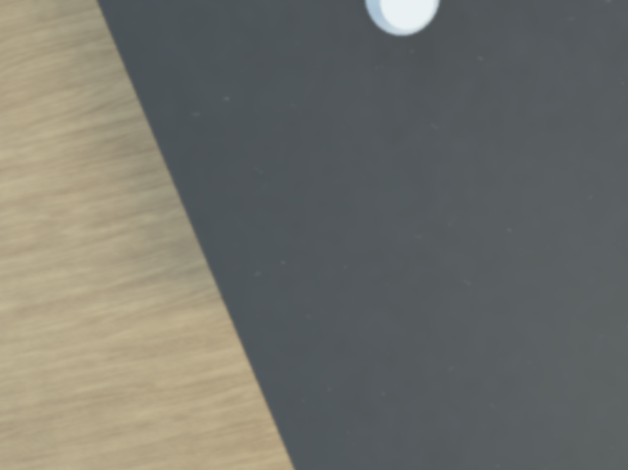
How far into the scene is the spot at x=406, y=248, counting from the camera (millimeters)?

542 mm

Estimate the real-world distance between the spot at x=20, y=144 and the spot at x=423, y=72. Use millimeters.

1210 mm

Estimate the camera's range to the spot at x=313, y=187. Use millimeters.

523 mm

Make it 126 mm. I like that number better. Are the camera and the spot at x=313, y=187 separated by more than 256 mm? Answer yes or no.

yes

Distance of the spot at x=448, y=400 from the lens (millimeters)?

614 mm

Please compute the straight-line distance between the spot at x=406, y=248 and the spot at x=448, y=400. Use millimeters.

185 mm

